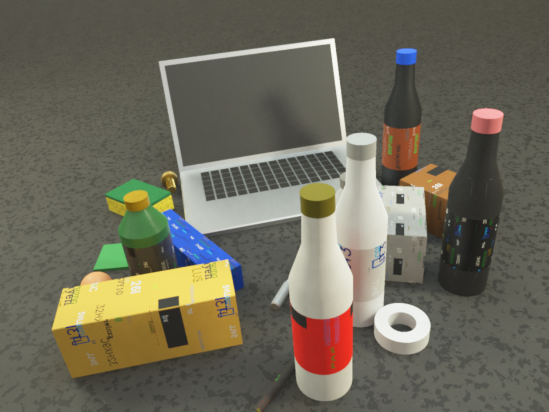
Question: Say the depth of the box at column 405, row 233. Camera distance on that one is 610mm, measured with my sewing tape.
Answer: It's 610mm away.

